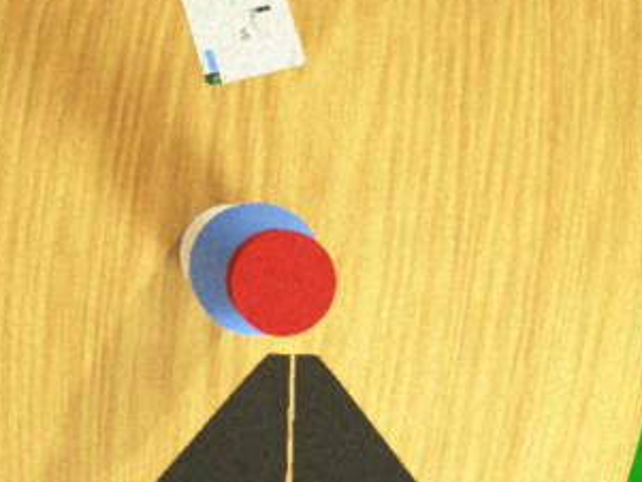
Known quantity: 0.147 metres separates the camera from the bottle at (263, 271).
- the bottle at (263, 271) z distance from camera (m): 0.147
